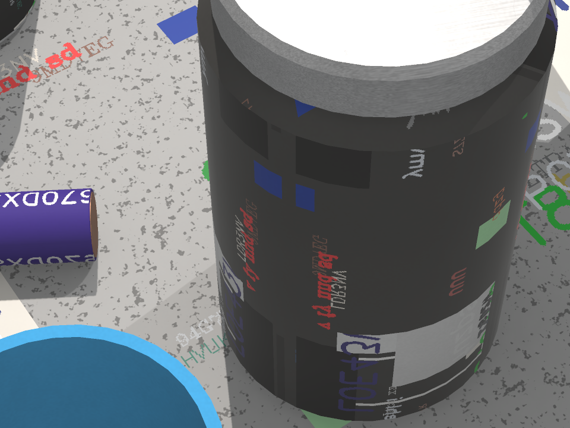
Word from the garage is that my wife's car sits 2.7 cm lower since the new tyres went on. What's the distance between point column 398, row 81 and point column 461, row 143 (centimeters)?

2.4 cm

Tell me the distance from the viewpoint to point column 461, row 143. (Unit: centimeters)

30.4 cm

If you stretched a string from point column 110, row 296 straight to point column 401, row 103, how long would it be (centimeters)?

15.6 cm

